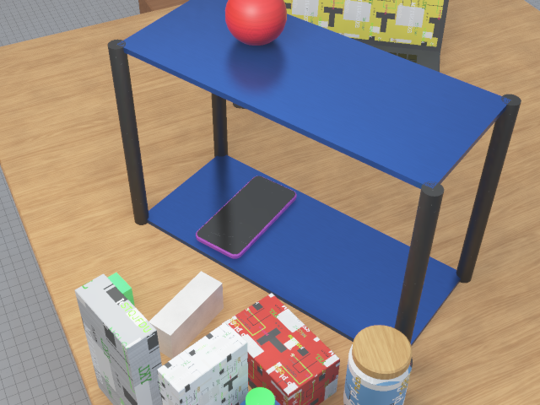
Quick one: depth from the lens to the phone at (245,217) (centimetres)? 113.7
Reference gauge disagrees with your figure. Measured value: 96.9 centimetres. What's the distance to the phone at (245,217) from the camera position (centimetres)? 96.9
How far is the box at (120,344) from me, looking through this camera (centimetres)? 66.4
